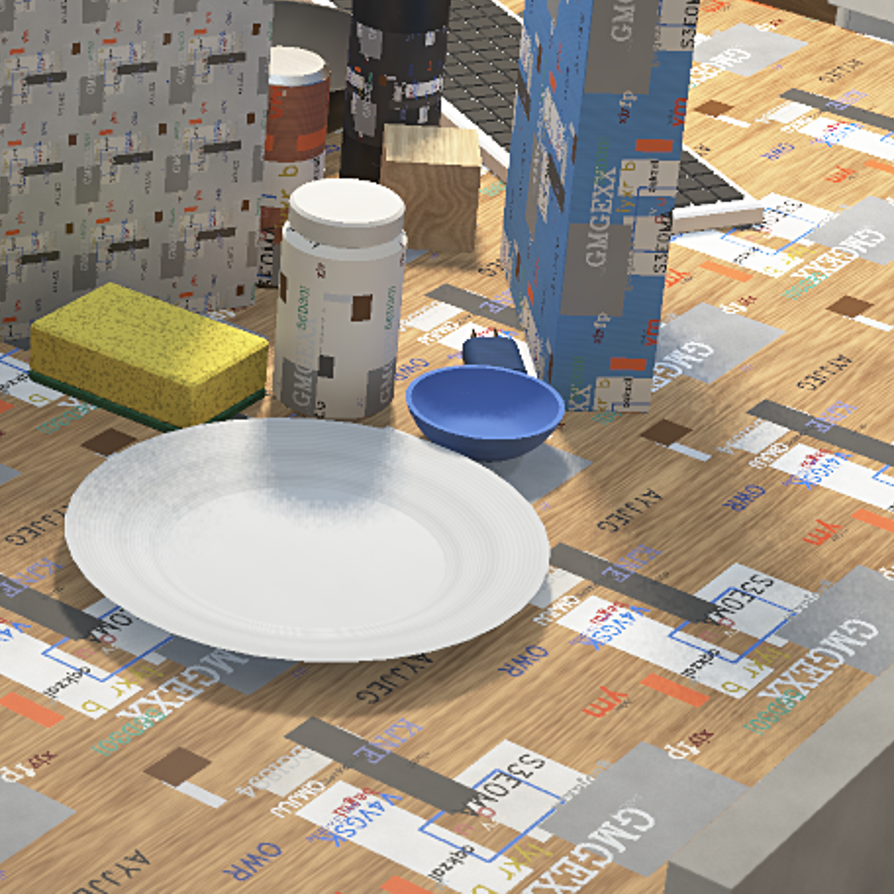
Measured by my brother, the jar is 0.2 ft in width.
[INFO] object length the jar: 0.4 ft
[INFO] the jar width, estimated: 0.2 ft
